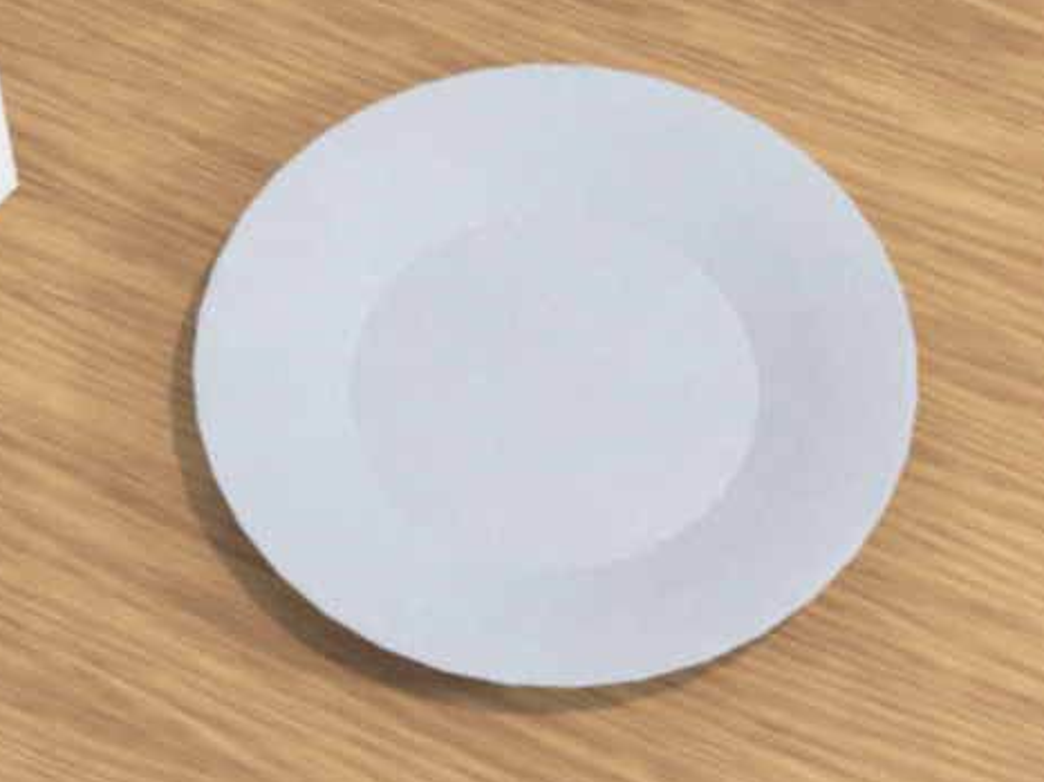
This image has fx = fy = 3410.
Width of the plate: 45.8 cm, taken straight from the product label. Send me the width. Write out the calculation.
Actual size = 45.8 cm (as stated)
Answer: 45.8 cm
